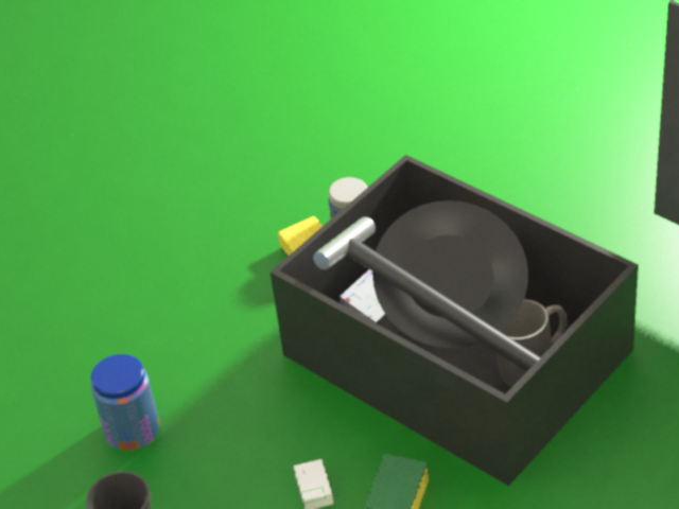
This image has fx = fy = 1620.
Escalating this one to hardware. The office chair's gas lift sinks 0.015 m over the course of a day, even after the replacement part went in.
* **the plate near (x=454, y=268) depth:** 2.24 m
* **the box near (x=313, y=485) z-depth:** 2.14 m
